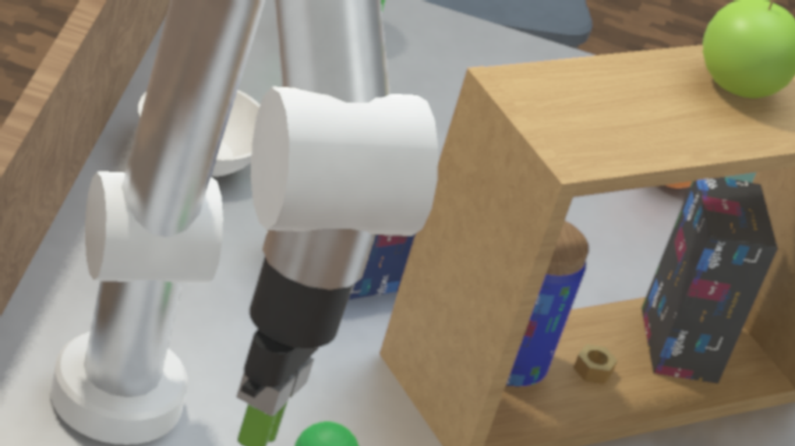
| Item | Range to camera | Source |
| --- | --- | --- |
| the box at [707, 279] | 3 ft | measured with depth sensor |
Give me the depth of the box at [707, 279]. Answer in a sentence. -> That's given as 3 ft.
